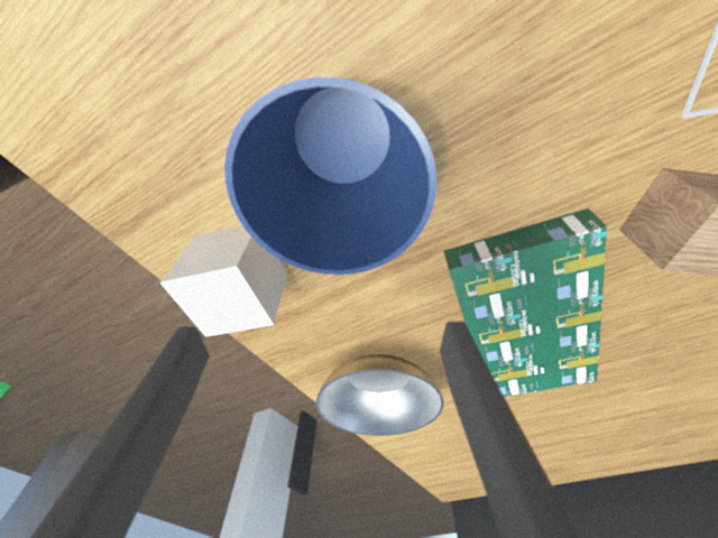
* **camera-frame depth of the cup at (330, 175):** 0.216 m
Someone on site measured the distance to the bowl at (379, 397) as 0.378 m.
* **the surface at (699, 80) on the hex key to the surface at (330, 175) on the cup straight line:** 0.208 m
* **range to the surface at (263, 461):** 1.997 m
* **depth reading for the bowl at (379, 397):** 0.378 m
